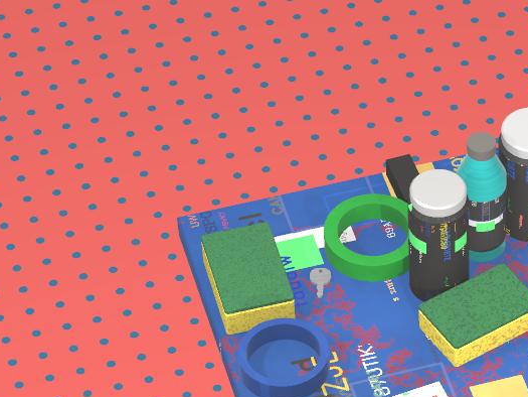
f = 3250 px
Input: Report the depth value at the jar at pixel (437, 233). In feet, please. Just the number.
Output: 10.9
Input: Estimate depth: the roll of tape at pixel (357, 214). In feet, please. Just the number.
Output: 11.4
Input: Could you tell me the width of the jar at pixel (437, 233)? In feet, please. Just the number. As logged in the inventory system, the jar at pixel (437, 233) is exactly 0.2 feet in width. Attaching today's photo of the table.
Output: 0.2
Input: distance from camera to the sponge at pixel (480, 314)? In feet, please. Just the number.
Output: 11.1
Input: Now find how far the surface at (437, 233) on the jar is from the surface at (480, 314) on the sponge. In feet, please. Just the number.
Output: 0.3
